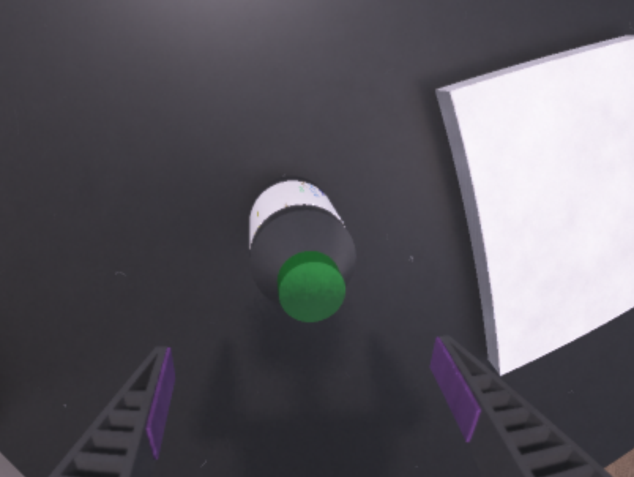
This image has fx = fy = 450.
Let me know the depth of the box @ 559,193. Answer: 302 mm
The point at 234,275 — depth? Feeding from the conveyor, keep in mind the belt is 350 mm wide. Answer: 317 mm
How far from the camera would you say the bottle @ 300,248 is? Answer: 210 mm
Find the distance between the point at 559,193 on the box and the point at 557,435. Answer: 241 mm
